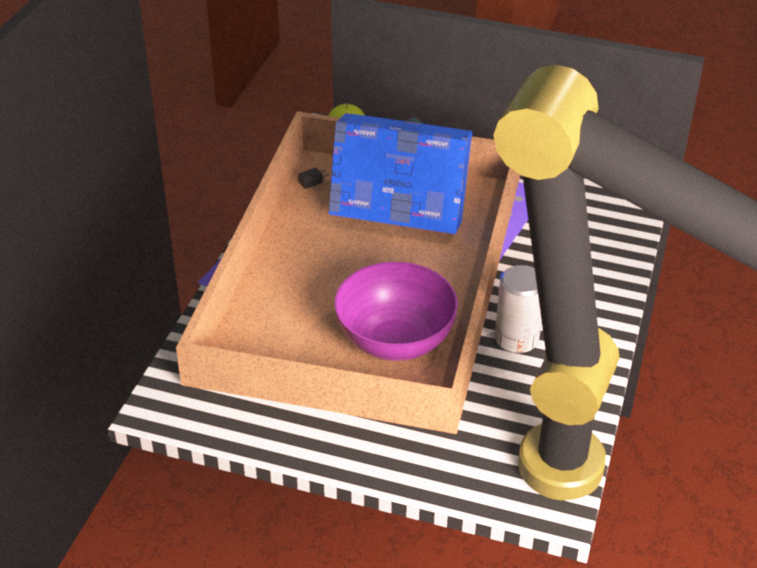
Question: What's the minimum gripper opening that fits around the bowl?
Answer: 0.18 metres

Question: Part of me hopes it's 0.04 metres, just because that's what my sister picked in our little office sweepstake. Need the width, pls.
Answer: 0.18 metres

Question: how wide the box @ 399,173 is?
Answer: 0.22 metres

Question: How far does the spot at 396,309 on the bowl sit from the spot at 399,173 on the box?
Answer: 0.24 metres

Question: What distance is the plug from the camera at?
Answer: 2.1 metres

